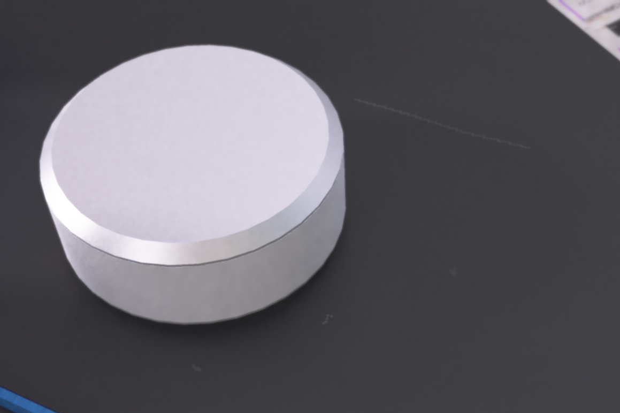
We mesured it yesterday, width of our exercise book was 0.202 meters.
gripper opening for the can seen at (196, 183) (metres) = 0.081
